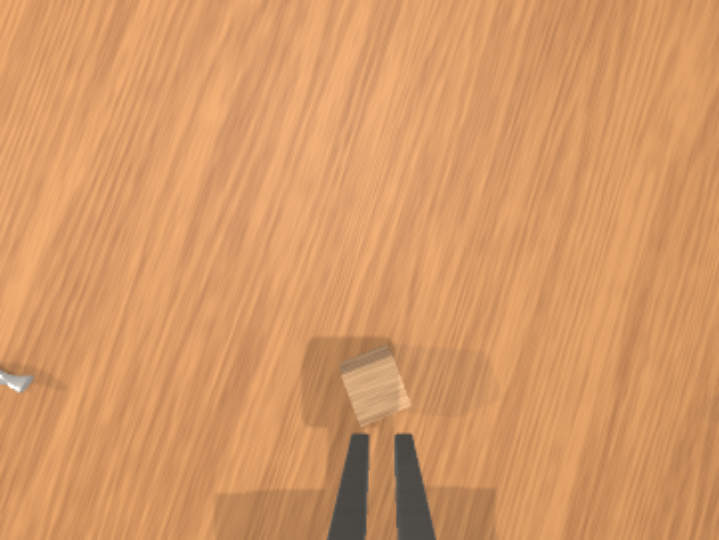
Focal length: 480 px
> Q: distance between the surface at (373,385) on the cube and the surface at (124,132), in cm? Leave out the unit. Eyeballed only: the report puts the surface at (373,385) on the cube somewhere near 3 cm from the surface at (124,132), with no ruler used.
16
